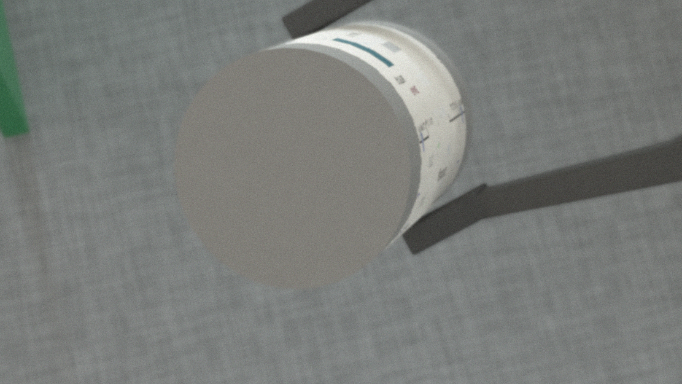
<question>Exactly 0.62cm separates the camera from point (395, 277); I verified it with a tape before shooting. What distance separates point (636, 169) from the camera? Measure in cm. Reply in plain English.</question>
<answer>It's about 53.2cm away.</answer>
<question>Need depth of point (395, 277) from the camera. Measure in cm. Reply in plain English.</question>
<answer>0.62cm can't be right. It looks like about 142cm.</answer>
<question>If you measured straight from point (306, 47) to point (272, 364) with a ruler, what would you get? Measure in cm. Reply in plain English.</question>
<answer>About 92.7cm.</answer>
